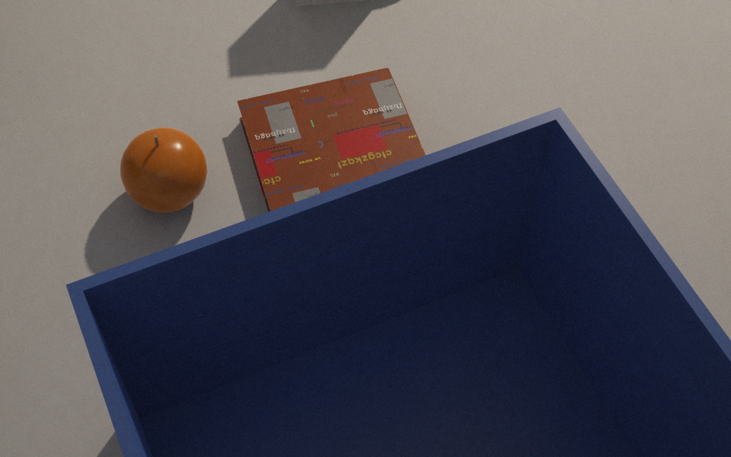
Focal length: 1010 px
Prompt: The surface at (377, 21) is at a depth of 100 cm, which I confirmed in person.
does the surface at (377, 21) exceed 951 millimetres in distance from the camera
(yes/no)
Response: Yes

